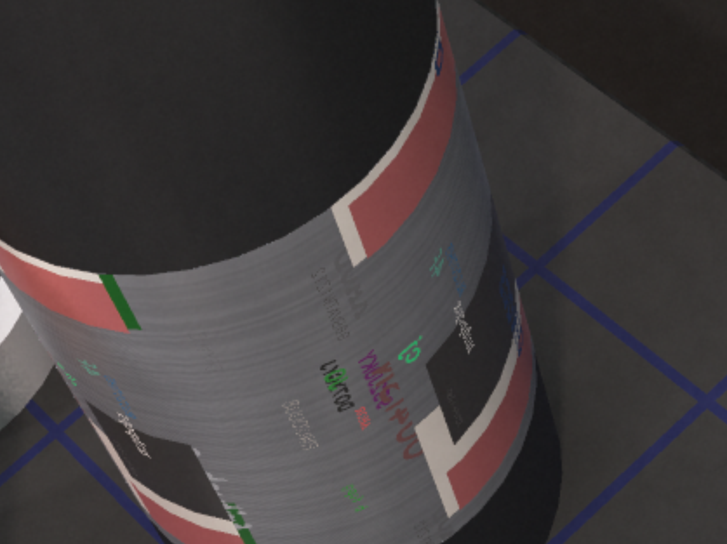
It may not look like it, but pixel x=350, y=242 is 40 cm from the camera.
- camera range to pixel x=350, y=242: 40 cm
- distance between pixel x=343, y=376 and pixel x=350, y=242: 4 cm
